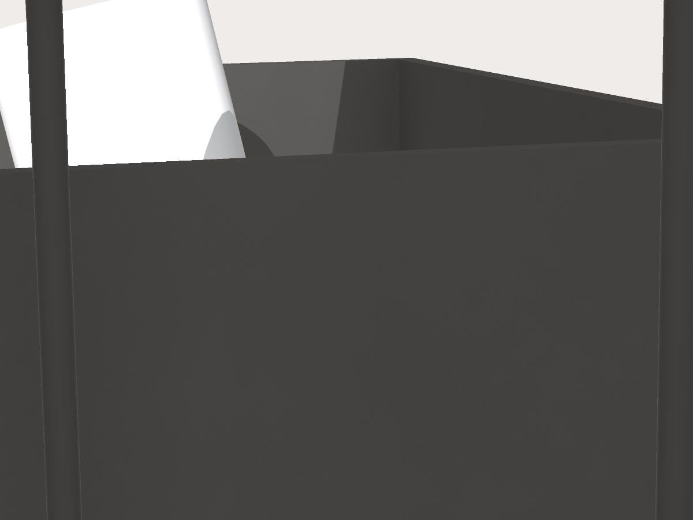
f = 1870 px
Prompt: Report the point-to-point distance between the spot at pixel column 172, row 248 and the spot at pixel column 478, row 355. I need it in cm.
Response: 9.1

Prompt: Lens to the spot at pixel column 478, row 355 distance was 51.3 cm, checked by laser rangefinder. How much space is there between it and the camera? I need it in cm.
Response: 51.3

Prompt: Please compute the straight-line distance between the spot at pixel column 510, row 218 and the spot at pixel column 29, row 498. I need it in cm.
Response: 14.8

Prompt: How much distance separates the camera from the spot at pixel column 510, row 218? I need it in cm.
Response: 50.9

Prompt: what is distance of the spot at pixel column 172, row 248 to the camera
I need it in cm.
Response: 48.4

